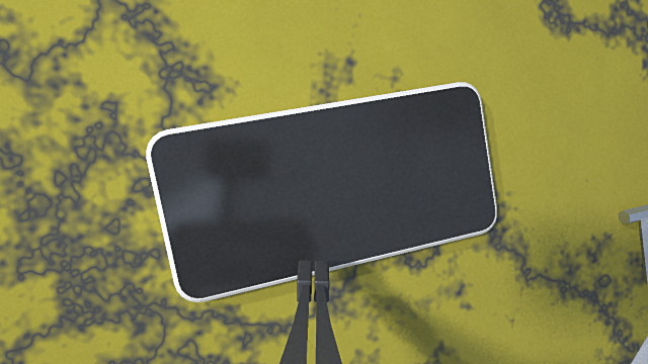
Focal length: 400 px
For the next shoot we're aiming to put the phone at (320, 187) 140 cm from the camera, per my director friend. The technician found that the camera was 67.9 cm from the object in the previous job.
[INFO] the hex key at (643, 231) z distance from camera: 20.3 cm
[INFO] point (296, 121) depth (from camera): 16 cm
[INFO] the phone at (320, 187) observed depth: 16.4 cm
